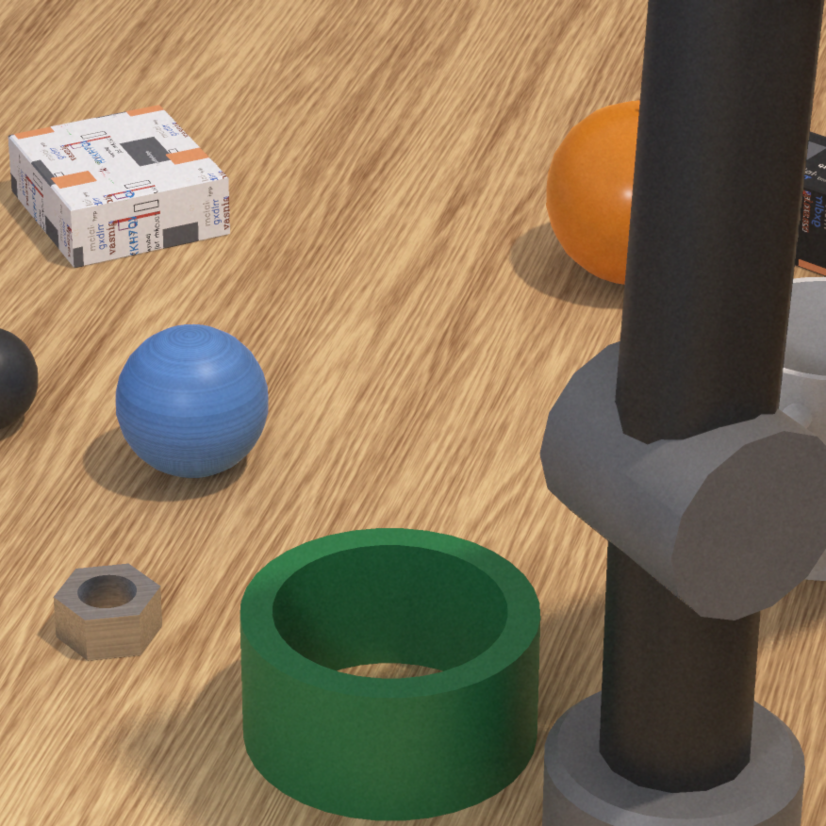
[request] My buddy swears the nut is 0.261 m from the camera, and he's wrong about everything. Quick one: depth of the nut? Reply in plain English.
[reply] Looks like 1.102 m.
